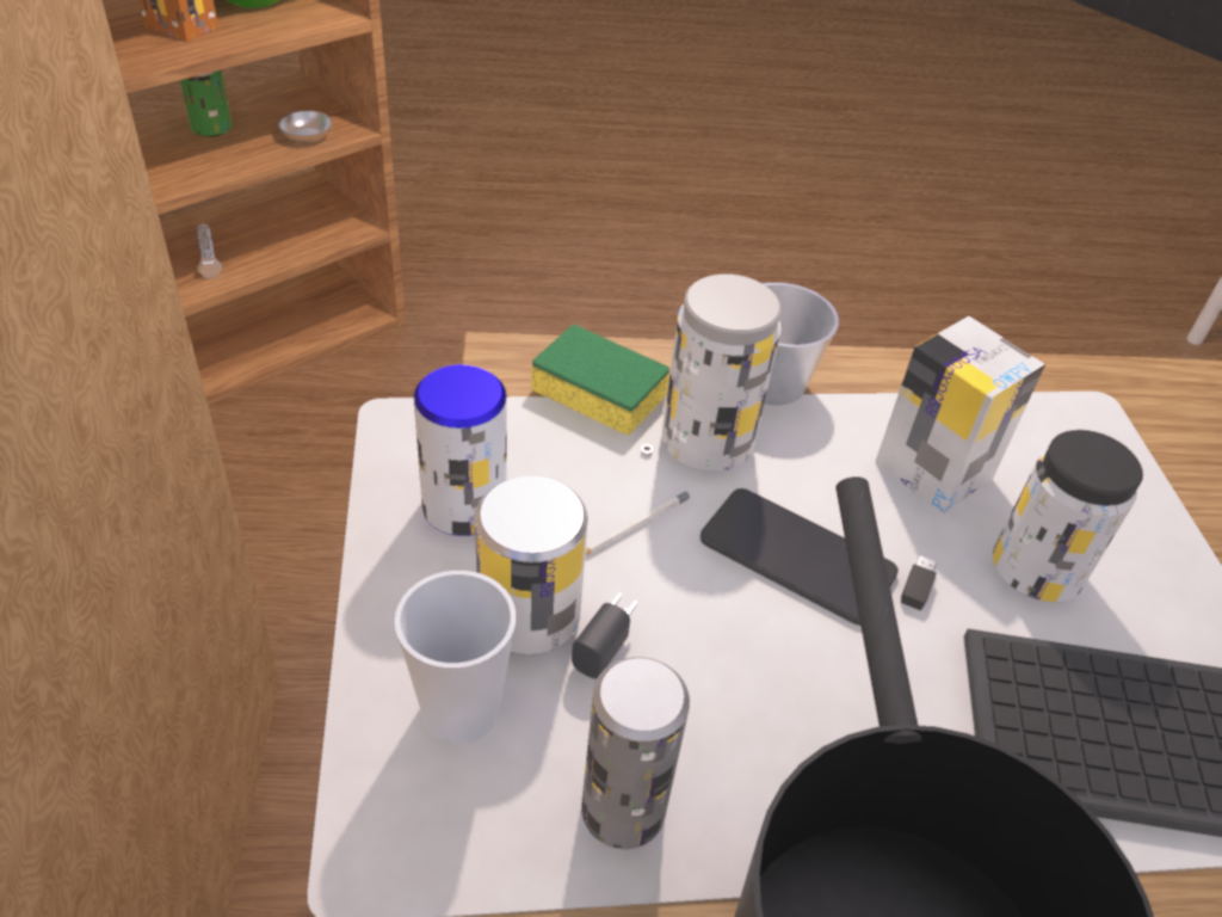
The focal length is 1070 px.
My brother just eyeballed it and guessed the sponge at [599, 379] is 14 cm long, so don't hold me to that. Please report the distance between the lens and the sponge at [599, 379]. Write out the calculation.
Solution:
Physical size ≈ 11.0 cm
Edge pixels: (542, 351), (656, 405)
Size in the image = sqrt((656 - 542)^2 + (405 - 351)^2) = 126 px
Depth = focal length * physical size / size in the image = 1070 * 11.0 / 126 = 93.4 cm
